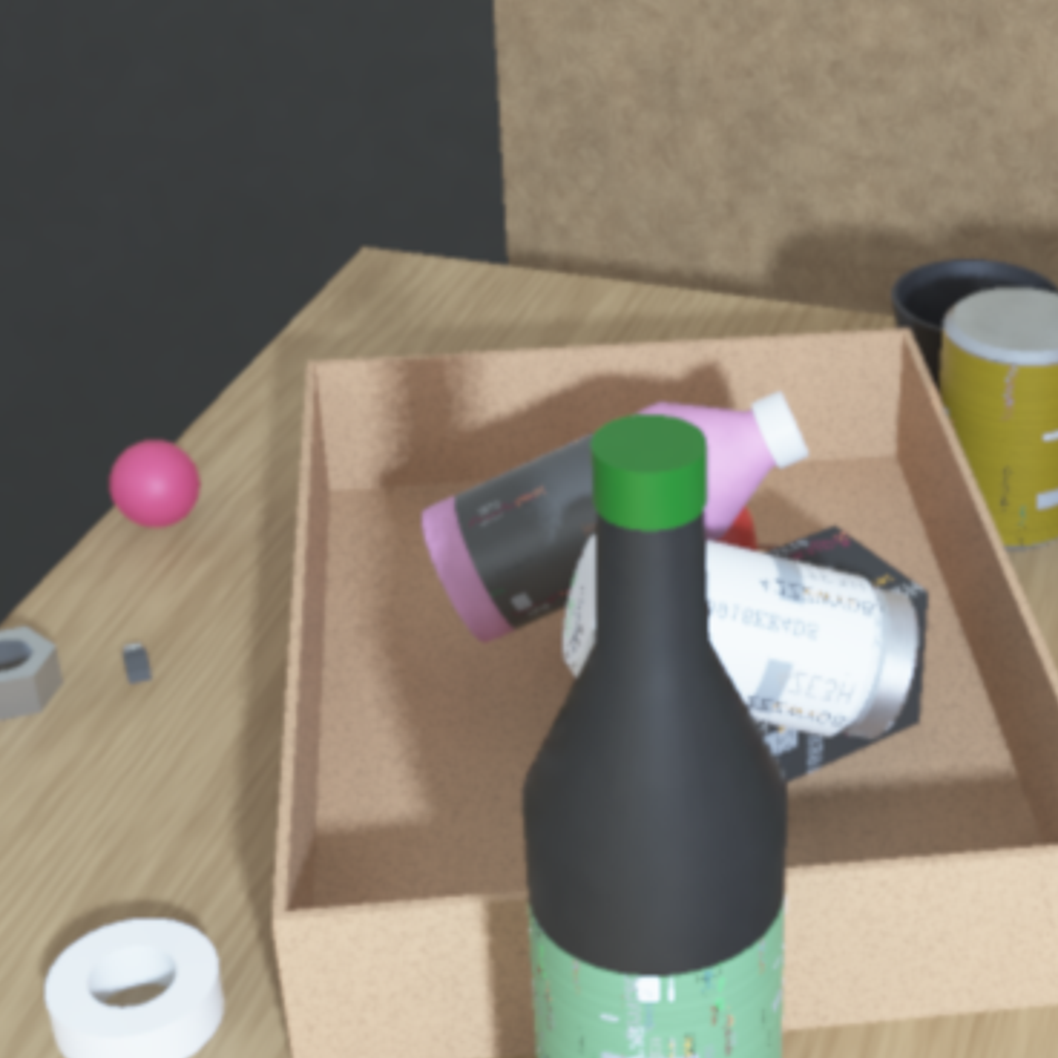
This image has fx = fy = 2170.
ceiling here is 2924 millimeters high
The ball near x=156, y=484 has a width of 41 millimeters.
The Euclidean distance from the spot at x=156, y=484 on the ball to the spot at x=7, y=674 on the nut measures 143 millimeters.
